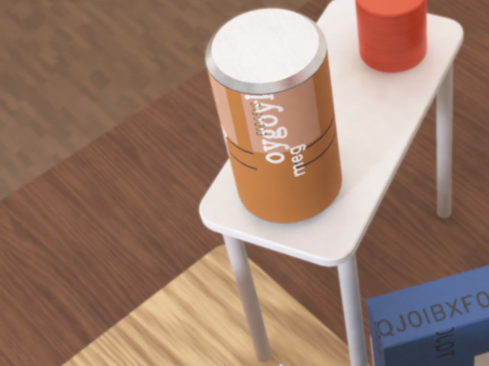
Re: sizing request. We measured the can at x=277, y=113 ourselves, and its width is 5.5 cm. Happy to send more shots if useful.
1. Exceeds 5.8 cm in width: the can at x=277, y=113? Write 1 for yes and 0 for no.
0
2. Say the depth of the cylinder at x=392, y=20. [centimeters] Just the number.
58.2
